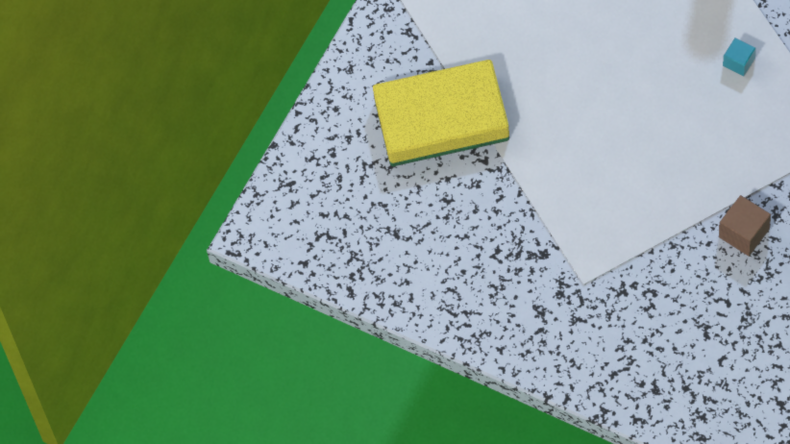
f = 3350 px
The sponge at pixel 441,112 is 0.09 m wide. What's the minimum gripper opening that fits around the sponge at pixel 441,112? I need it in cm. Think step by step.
Actual size = 9.0 cm (given)
So the width is 9.0 cm.
